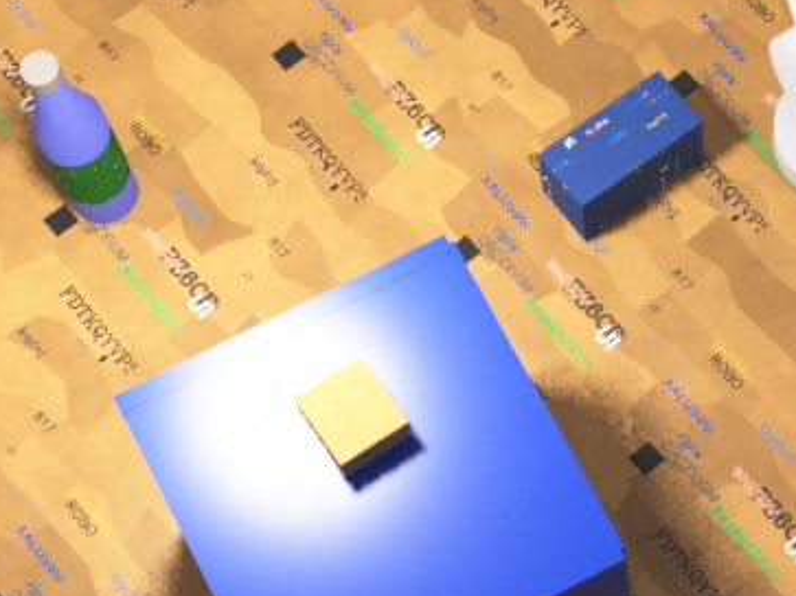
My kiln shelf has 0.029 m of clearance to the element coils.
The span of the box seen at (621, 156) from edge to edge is 0.08 m.
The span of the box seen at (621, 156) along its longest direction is 0.14 m.
